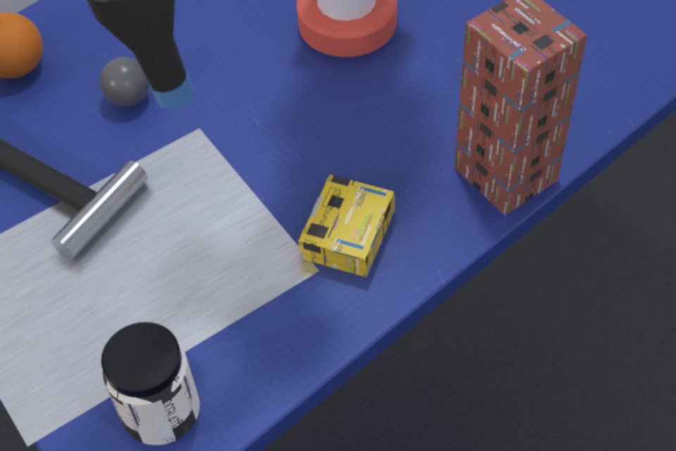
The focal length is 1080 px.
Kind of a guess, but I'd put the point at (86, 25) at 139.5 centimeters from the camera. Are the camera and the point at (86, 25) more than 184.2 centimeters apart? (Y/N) N.
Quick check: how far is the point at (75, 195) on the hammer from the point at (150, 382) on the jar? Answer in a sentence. They're about 27.5 centimeters apart.
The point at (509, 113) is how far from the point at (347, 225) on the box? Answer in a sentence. It's about 18.1 centimeters.
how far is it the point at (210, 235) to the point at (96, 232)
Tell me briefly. roughly 10.7 centimeters
